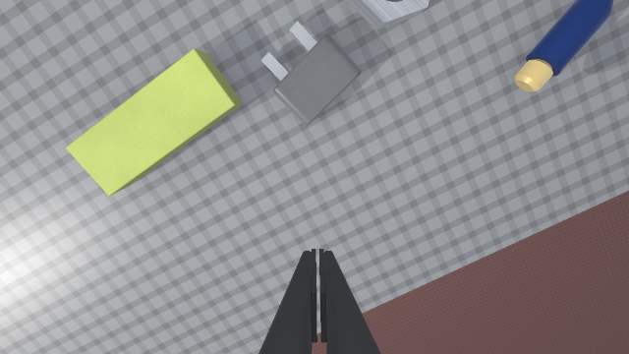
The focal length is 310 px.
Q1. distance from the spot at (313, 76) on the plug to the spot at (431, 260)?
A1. About 14.5 centimetres

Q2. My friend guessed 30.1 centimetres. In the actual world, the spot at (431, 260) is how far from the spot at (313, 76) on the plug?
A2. About 14.5 centimetres

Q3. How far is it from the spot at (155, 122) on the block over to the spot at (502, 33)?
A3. About 19.9 centimetres

